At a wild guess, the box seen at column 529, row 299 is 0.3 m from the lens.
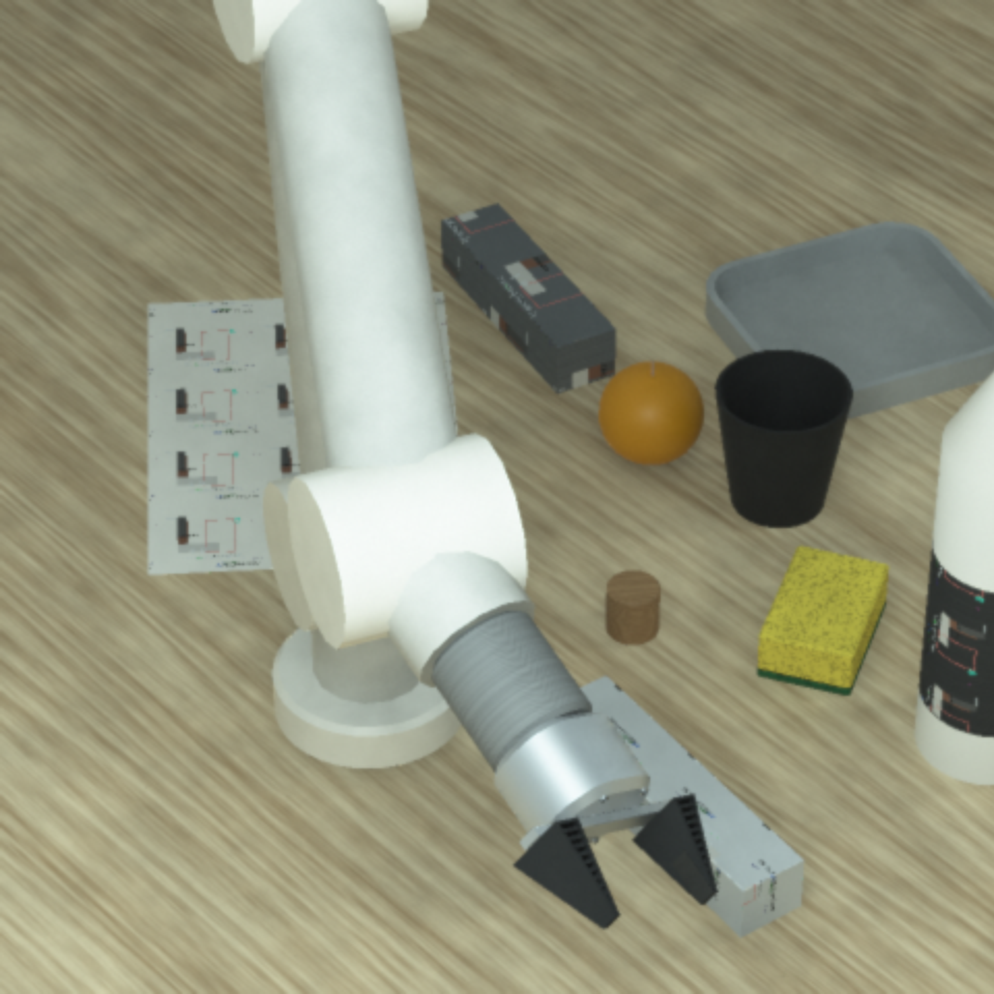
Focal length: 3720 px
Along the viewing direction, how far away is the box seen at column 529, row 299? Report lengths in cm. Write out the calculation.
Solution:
Physical span ≈ 6.0 cm
Edges: (495, 326), (559, 269)
Span in the image = √((559 - 495)² + (326 - 269)²) = 86 px
Distance = focal length × physical span / span in the image = 3720 × 6.0 / 86 = 259.5 cm
